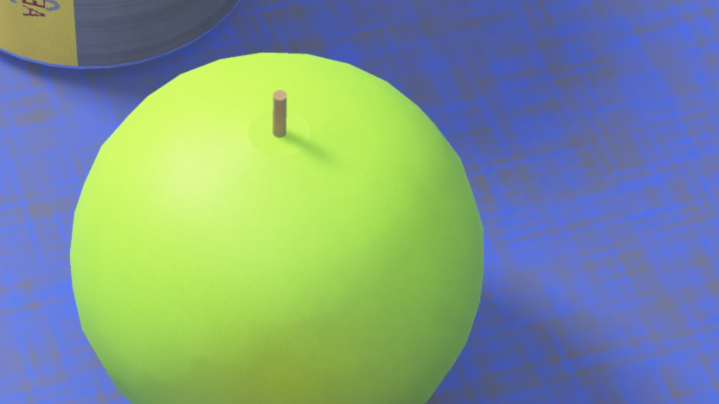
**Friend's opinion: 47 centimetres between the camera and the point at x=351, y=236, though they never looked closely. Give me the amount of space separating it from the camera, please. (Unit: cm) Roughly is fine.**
~49 centimetres

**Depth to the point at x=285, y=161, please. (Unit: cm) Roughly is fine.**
~50 centimetres

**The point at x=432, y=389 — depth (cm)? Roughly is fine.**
~52 centimetres

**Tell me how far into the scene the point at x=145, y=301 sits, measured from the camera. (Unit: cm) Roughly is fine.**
~50 centimetres

